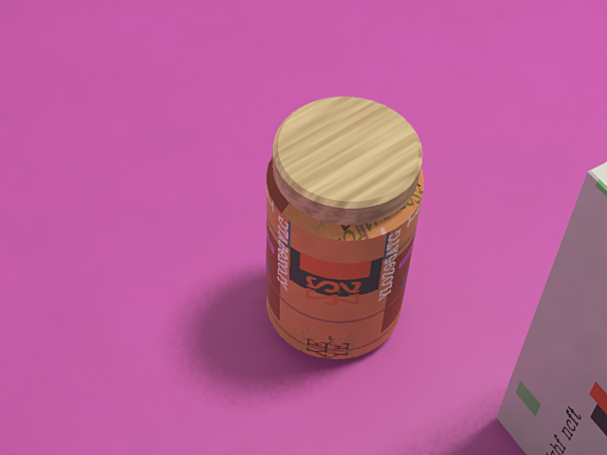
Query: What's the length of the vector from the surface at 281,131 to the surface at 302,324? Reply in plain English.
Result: Around 10.1 cm.
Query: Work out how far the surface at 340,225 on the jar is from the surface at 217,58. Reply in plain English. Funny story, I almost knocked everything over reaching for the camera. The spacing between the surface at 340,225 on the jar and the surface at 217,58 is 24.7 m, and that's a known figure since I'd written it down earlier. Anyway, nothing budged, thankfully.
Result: That 24.7 m doesn't fit this picture. I'd estimate 24.7 cm.
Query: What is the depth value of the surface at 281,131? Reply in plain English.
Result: About 44.7 cm.
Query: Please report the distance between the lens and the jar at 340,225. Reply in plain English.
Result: That's 43.7 cm.
